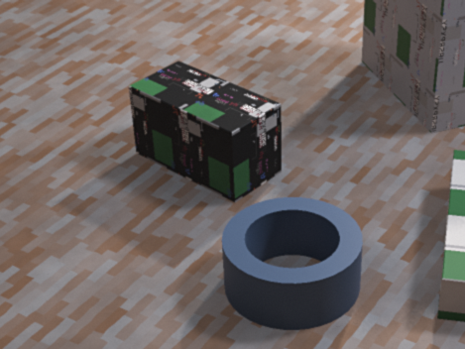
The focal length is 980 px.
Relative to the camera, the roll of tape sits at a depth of 0.741 m.
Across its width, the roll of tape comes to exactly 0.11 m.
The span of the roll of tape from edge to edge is 0.11 m.
